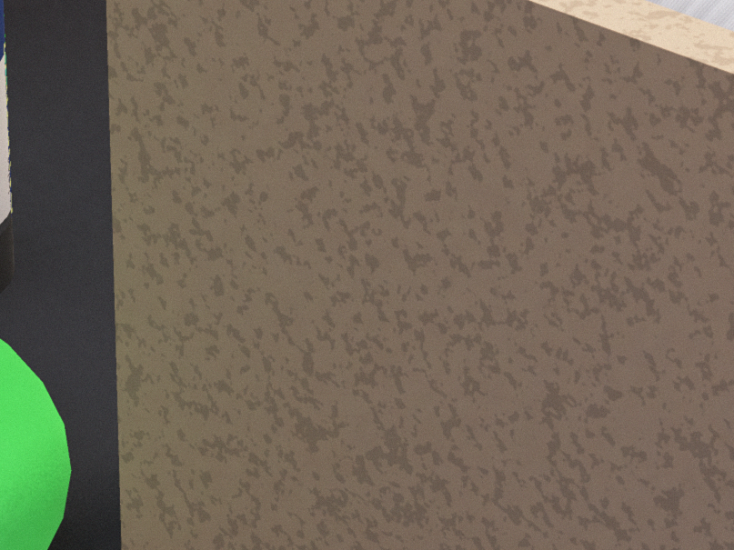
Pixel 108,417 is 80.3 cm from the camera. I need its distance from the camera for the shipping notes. 80.3 cm
